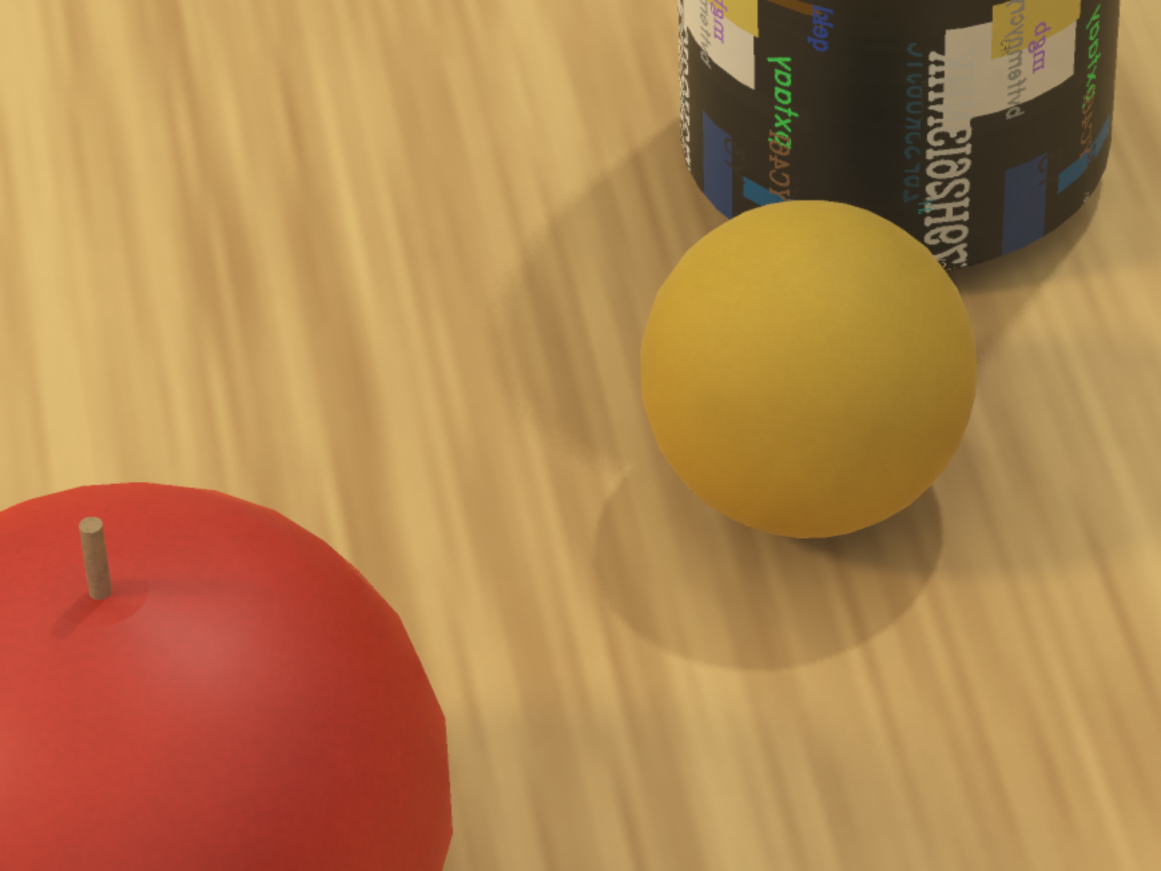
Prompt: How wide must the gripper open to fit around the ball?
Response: 43 mm.

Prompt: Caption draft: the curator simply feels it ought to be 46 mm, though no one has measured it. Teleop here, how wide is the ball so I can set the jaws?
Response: 43 mm.

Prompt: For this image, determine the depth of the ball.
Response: 540 mm.

